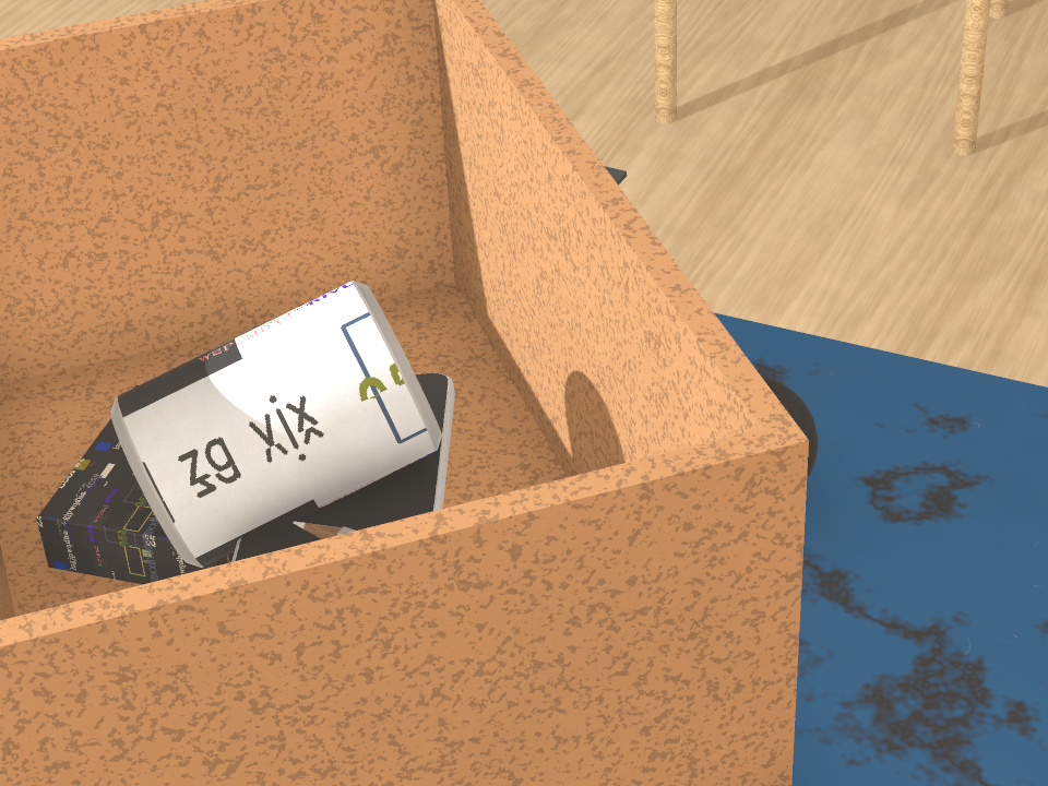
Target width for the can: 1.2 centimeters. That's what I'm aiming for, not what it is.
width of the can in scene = 7.2 centimeters
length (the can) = 11 centimeters
